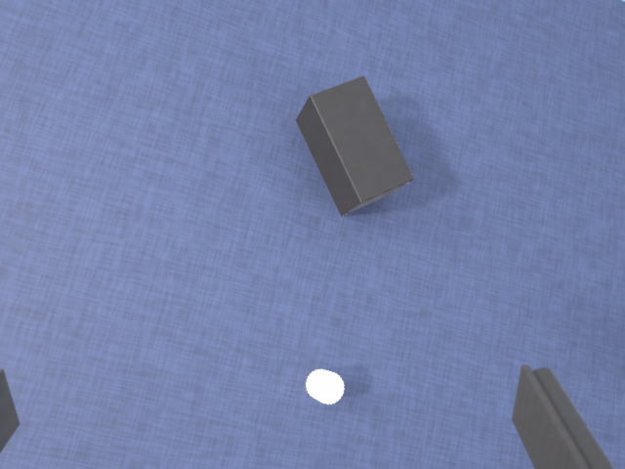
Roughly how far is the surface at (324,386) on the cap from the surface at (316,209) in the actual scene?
It's about 11 centimetres.
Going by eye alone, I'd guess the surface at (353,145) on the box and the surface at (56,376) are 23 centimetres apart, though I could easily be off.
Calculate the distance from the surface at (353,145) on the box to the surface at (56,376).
approx 21.1 centimetres
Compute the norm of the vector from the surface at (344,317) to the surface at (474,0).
25.8 centimetres
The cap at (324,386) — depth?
31 centimetres, roughly.
